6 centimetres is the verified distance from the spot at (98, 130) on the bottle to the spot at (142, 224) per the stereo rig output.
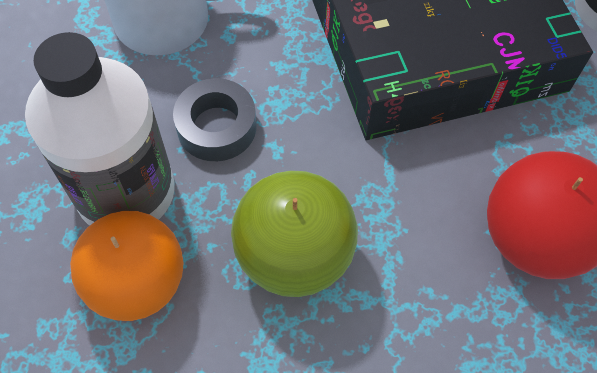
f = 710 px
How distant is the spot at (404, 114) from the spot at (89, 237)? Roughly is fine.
Roughly 20 centimetres.
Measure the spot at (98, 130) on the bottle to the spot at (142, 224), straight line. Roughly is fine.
6 centimetres.
